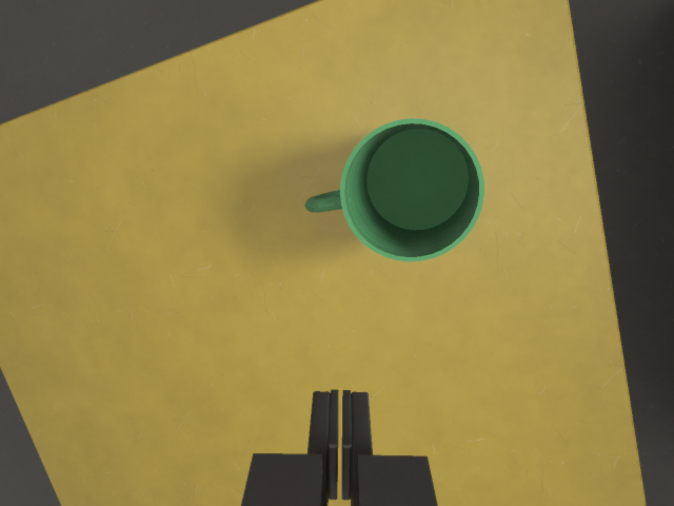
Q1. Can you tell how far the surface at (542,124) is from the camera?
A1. 334 millimetres

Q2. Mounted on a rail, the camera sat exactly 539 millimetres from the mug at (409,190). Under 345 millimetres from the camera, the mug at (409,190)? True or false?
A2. false

